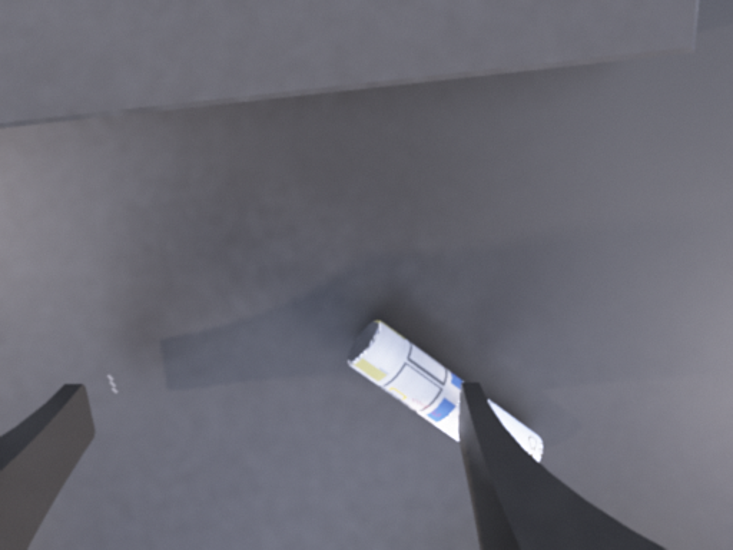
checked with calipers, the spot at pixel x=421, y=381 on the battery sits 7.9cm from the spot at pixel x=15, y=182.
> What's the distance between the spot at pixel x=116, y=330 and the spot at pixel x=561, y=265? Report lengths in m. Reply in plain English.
The segment joining the spot at pixel x=116, y=330 and the spot at pixel x=561, y=265 has a length of 0.084 m.
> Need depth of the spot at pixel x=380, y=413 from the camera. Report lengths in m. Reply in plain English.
The distance between the lens and the spot at pixel x=380, y=413 is 0.12 m.
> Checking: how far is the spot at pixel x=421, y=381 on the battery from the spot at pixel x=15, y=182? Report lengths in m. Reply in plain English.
Measured in 3D, the distance from the spot at pixel x=421, y=381 on the battery to the spot at pixel x=15, y=182 is 0.079 m.
